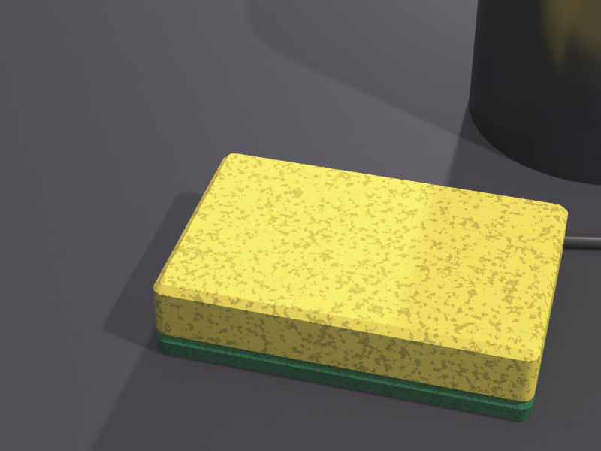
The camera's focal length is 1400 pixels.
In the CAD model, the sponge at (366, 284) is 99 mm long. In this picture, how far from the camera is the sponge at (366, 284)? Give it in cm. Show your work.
Physical span ≈ 9.9 cm, as given
Opposite edges: (176, 243), (551, 314)
Span in the image = √((551 - 176)² + (314 - 243)²) = 382 px
Depth = focal length · physical span / span in the image = 1400 · 9.9 / 382 = 36.3 cm
